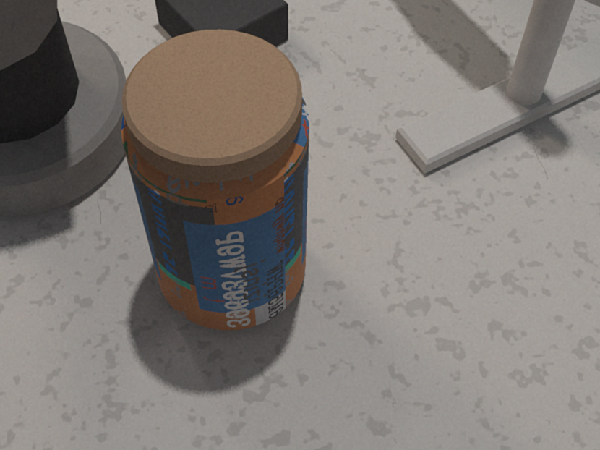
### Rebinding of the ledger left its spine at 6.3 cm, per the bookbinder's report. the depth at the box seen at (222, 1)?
Around 53 cm.

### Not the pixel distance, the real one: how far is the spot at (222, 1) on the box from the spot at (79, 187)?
Around 14.7 cm.

